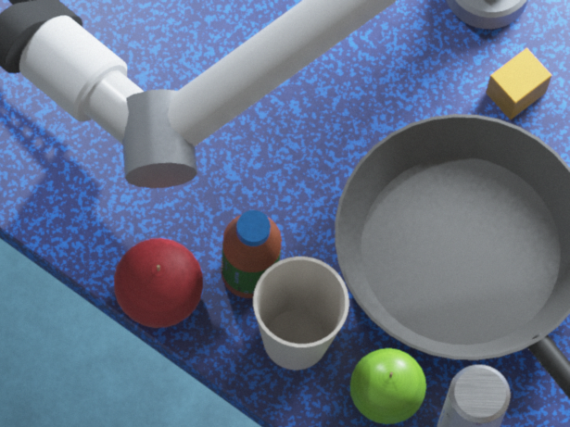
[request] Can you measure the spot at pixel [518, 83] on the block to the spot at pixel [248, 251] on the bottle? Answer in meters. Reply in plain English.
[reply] I'd say 0.32 m.
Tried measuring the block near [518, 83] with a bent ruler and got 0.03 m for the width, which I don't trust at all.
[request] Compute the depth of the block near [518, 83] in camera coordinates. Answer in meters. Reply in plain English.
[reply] 2.74 m or so.
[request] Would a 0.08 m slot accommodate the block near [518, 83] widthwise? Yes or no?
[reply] yes
